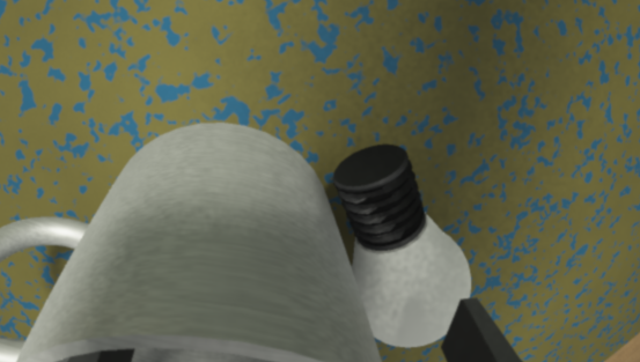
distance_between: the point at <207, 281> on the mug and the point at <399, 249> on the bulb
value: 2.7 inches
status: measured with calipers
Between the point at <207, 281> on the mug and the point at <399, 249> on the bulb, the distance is 2.7 inches.
